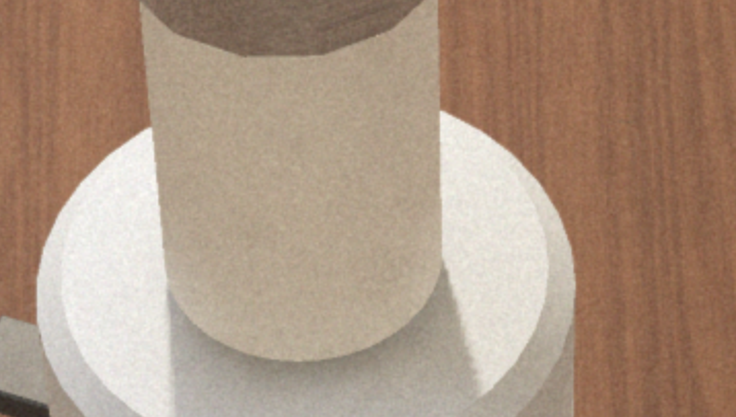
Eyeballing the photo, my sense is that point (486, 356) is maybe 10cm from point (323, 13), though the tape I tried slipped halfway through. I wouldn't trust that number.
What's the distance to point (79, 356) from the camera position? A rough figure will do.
about 61cm
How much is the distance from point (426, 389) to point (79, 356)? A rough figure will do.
about 5cm
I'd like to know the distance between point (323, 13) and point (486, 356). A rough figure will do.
about 8cm
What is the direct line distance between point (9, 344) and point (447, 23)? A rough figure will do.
about 35cm
